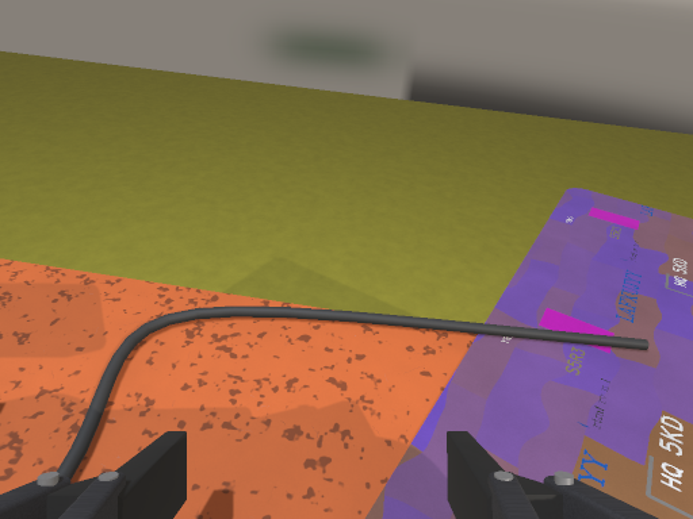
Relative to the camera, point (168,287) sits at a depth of 29.3 centimeters.
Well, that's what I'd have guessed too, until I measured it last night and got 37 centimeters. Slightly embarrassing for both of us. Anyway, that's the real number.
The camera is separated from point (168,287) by 37 centimeters.
